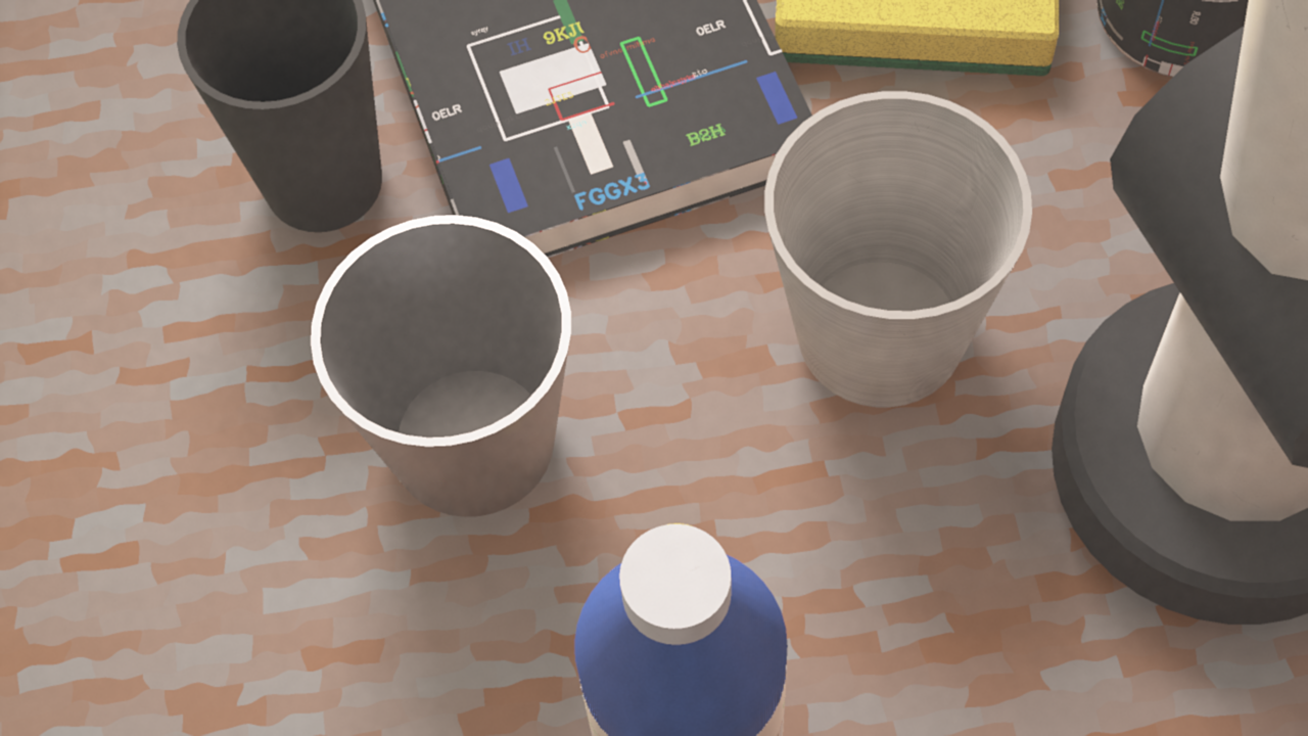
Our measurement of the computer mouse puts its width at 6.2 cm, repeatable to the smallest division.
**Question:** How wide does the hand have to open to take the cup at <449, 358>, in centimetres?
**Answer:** 8.7

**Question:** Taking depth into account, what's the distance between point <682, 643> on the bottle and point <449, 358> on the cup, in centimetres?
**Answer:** 24.8

